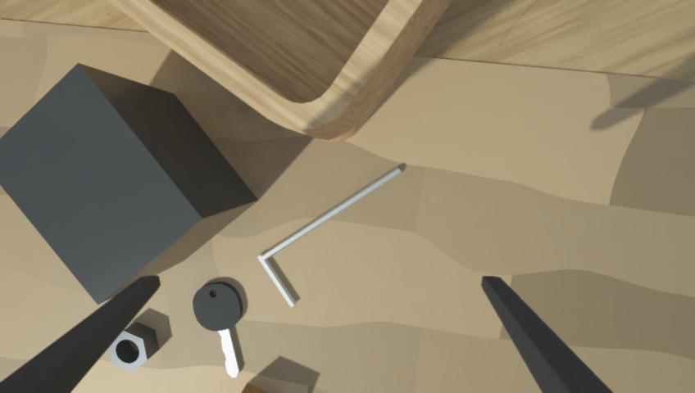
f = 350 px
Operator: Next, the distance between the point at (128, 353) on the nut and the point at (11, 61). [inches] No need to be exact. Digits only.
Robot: 6
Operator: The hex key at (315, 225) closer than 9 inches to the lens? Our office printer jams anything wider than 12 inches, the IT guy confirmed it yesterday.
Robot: yep
